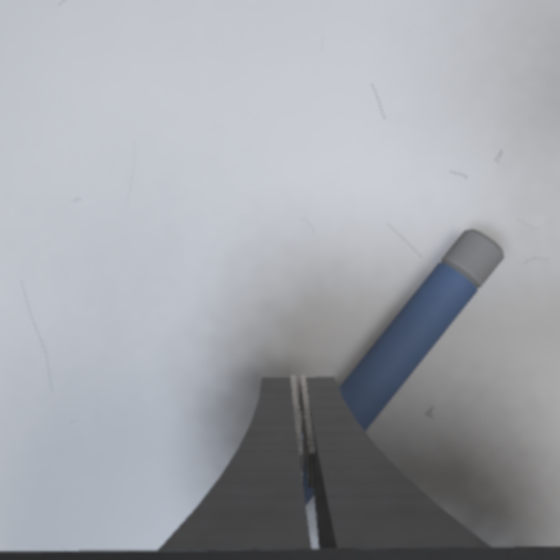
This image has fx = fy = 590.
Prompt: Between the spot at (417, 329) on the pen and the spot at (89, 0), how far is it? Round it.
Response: 6in

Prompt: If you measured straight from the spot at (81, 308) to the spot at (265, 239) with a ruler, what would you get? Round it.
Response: 2in

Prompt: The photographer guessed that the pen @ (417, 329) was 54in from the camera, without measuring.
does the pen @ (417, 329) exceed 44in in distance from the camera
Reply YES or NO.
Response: NO

